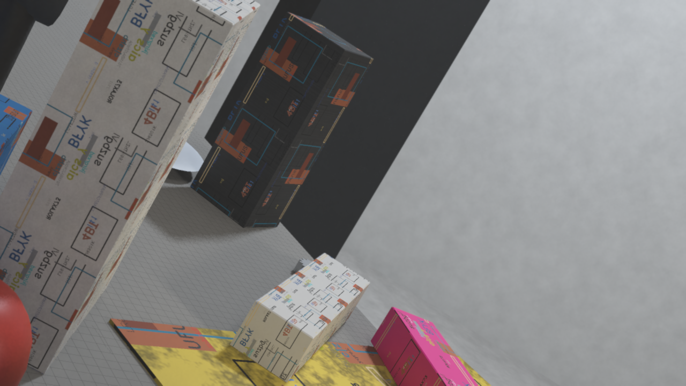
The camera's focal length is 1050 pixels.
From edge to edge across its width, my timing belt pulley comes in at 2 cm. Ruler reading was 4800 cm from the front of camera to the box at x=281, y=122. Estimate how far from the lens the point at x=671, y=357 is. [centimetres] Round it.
330 cm
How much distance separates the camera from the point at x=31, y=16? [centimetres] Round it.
78 cm
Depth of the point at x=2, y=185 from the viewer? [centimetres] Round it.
80 cm
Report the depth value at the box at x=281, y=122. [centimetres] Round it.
Roughly 99 cm. The 4800 cm figure must have the wrong number or unit.
